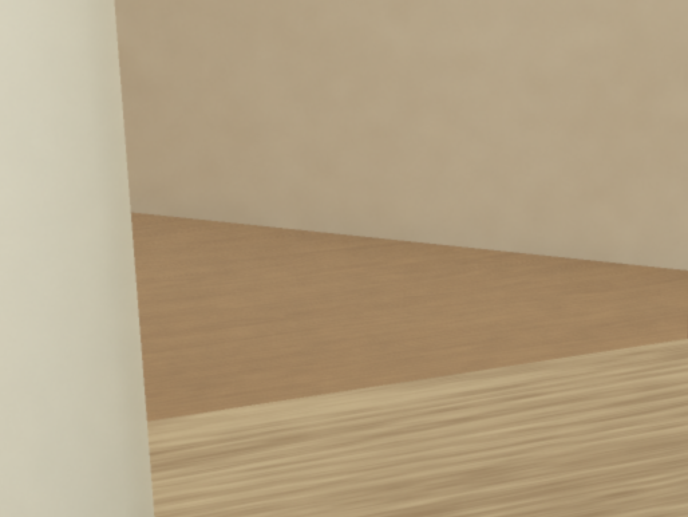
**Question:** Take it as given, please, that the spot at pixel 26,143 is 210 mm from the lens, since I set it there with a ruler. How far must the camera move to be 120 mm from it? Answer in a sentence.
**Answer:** That would be 90 mm.

